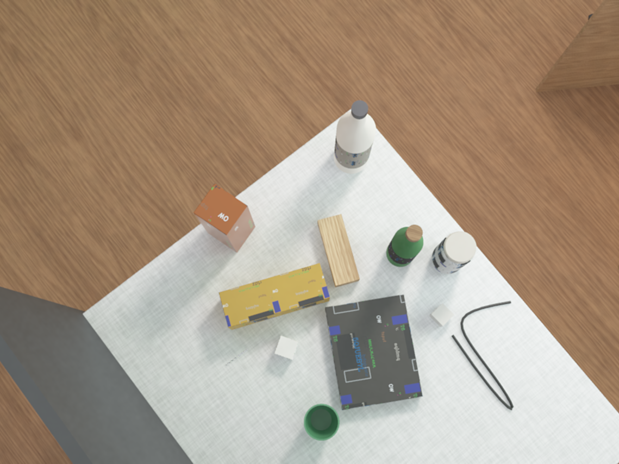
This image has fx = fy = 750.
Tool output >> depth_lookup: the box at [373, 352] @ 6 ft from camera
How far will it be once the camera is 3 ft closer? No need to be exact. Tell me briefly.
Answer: Going by the figure you gave, it's 3 ft.
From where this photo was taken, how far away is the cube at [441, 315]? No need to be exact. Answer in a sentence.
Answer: Along the camera's viewing axis, the cube at [441, 315] is 6 ft out.
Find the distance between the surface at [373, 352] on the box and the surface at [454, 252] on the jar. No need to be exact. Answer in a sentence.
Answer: The segment joining the surface at [373, 352] on the box and the surface at [454, 252] on the jar has a length of 1 ft.
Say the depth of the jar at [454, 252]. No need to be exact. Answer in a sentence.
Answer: Seen from the camera, the jar at [454, 252] lies at a depth of 6 ft.
